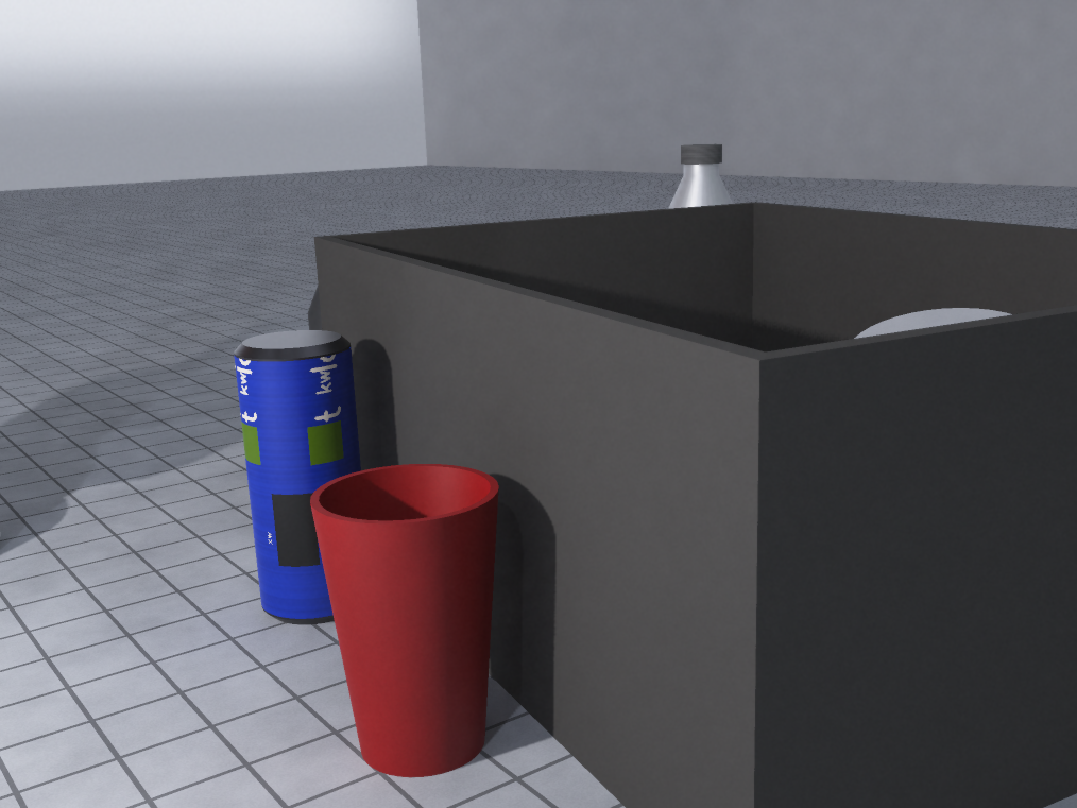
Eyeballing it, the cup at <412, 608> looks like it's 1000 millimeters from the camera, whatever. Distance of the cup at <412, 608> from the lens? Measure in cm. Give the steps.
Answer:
Actual span ≈ 11.5 cm
Edges: (404, 465), (404, 776)
Span in pixels = 776 - 465 = 311 px
Focal length ≈ 1150 px
Distance = focal length · actual span / span in pixels = 1150 · 11.5 / 311 = 42.5 cm
